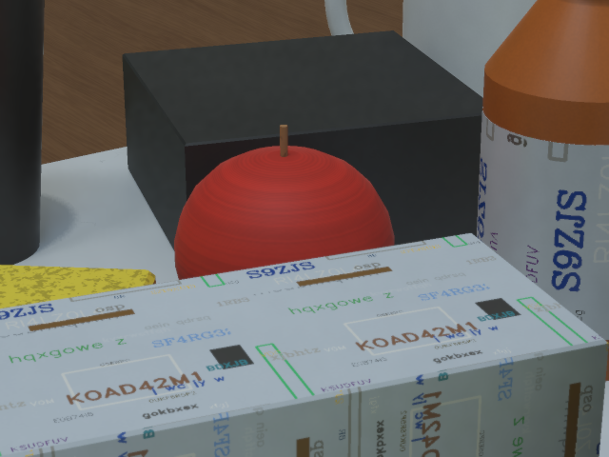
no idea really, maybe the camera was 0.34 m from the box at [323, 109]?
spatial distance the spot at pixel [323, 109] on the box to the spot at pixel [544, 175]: 0.133 m
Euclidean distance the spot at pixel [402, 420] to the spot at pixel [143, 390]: 0.058 m
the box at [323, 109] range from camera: 0.577 m
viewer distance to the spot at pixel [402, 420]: 0.338 m
